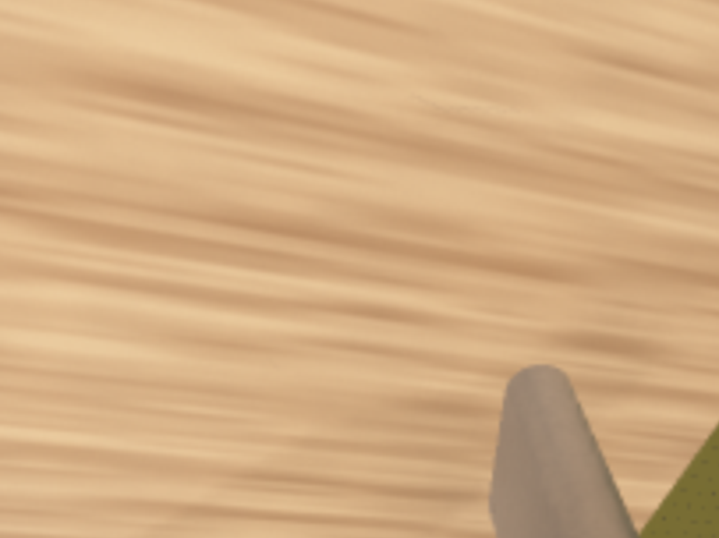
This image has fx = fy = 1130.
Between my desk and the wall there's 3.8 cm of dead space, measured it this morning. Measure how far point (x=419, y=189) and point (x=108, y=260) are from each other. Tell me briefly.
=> A string stretched from point (x=419, y=189) to point (x=108, y=260) would measure 6.8 cm.
